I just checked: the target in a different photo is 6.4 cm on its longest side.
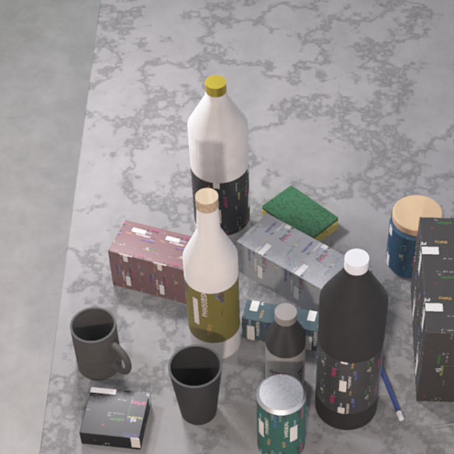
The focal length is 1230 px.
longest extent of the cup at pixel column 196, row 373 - 11 cm
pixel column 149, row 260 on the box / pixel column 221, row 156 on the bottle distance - 19 cm
